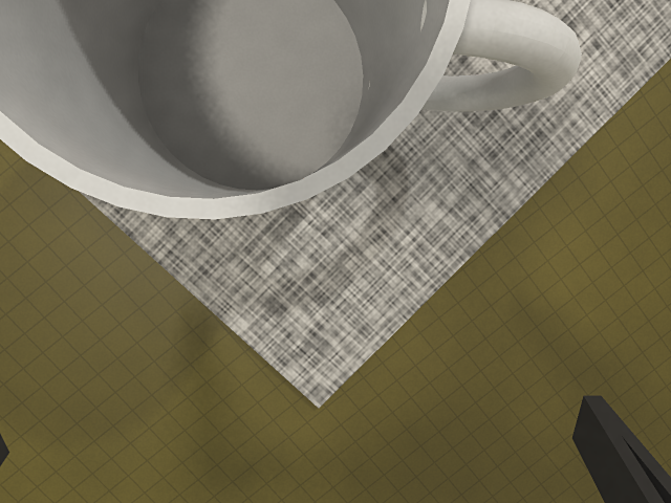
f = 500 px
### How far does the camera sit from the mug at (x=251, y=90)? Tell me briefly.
Depth: 166 mm.

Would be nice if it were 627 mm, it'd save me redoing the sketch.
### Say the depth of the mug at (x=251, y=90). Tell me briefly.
166 mm, roughly.

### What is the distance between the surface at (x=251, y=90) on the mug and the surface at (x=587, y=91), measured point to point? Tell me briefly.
Looks like 118 mm.

